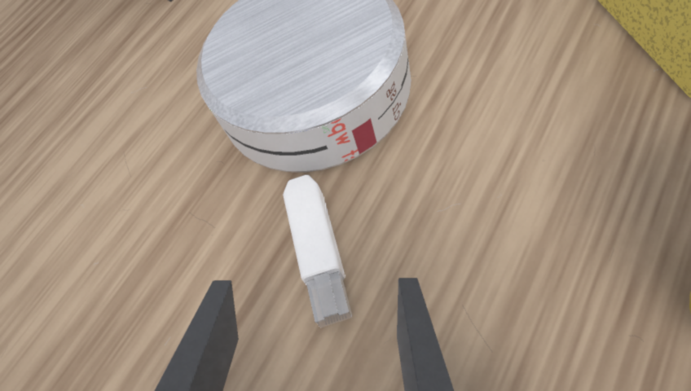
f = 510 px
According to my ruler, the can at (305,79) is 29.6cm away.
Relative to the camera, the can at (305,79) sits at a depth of 29.6cm.
